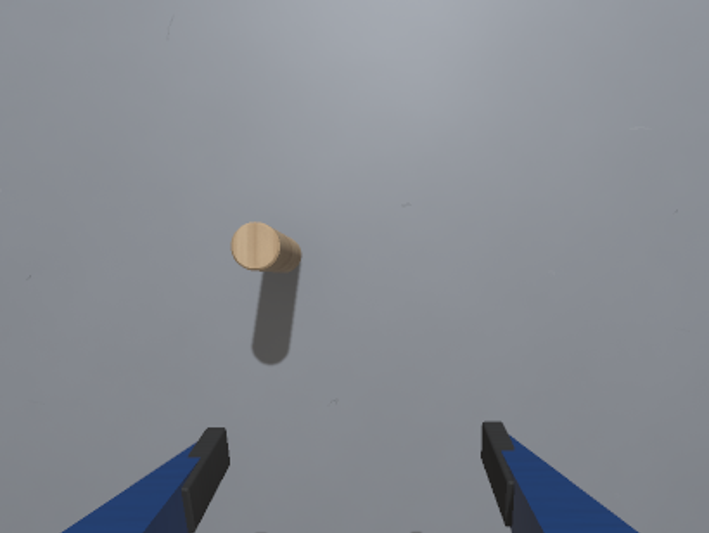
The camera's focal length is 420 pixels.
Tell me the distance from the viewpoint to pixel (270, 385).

24.1 centimetres

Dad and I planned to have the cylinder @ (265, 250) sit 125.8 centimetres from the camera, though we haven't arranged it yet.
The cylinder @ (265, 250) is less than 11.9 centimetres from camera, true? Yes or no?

no

